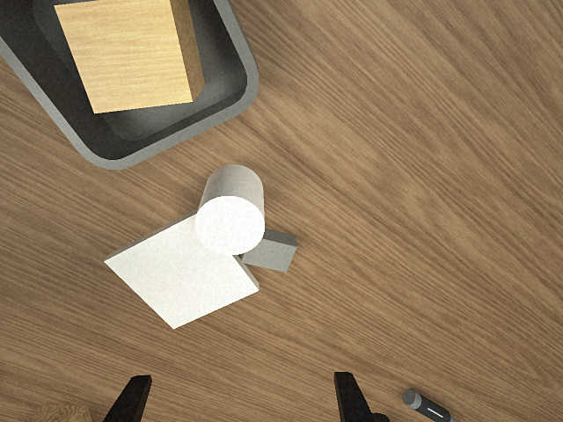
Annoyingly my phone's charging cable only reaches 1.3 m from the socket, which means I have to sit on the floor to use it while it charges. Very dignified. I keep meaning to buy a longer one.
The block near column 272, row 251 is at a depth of 0.262 m.
